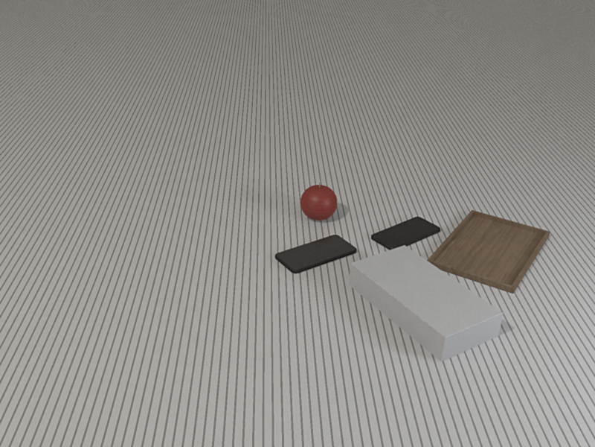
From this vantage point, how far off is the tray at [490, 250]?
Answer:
133.1 centimetres.
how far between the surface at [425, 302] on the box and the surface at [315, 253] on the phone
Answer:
27 centimetres.
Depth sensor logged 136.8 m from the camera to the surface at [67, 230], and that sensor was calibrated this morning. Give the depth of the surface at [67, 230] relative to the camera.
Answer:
It looks closer to 136.8 centimetres, so I'd double-check that 136.8 m.
